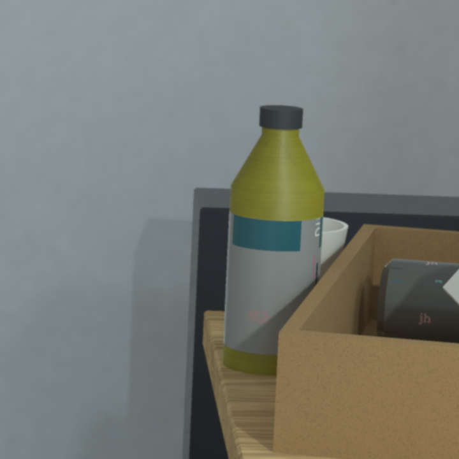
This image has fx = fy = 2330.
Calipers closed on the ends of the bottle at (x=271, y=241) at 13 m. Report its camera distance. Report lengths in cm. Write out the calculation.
13 m can't be right, so I'll go by the picture.
True size: about 18.7 cm
Opposite edges: (268, 375), (281, 105)
Apparent size = sqrt((281 - 268)^2 + (375 - 105)^2) = 270 px
Distance = focal length * true size / apparent size = 2330 * 18.7 / 270 = 161.4 cm
